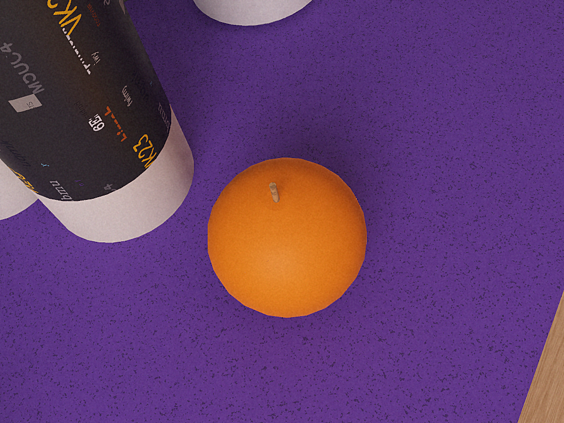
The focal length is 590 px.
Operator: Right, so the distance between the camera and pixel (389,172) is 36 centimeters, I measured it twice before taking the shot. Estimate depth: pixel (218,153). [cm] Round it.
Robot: 38 centimeters
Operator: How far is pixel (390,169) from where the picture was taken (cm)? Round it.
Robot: 36 centimeters
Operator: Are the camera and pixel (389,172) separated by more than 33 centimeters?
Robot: yes
